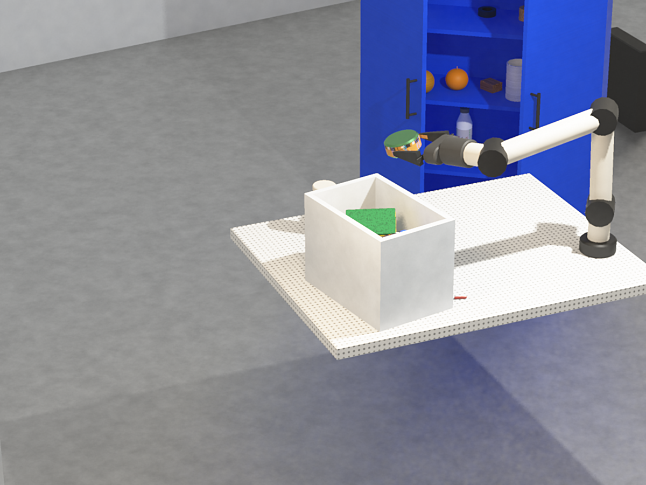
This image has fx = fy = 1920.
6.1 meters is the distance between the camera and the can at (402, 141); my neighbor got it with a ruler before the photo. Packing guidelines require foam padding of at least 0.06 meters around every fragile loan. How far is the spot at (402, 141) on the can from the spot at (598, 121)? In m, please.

I get 0.63 meters.

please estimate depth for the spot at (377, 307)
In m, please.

5.67 meters.

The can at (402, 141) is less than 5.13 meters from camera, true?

No.

